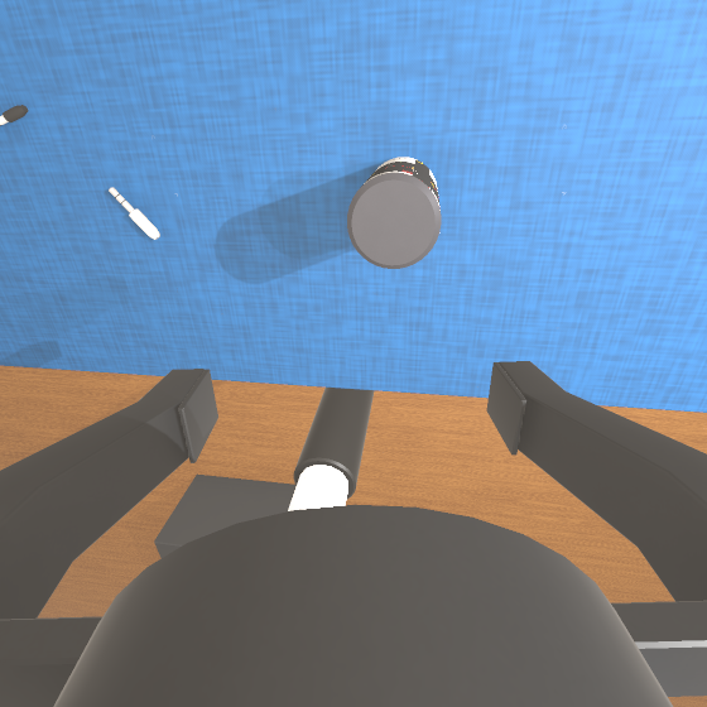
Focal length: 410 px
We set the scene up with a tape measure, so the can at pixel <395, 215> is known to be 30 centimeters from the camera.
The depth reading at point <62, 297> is 54.2 centimeters.
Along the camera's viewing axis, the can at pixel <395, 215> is 30 centimeters out.
